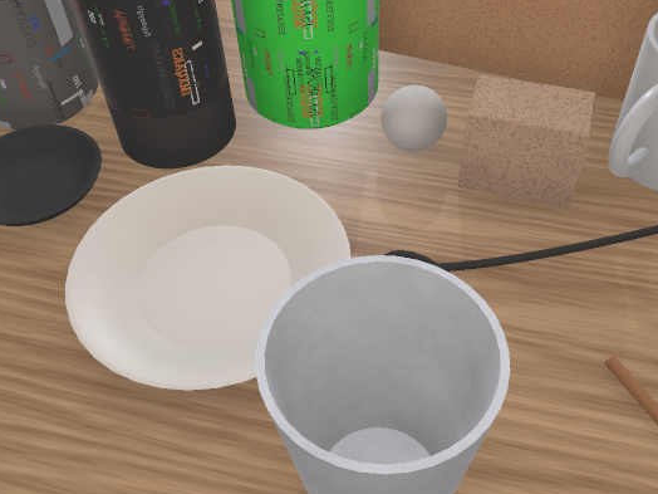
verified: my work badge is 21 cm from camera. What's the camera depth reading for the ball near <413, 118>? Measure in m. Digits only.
0.437
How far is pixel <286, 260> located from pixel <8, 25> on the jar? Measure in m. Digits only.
0.212
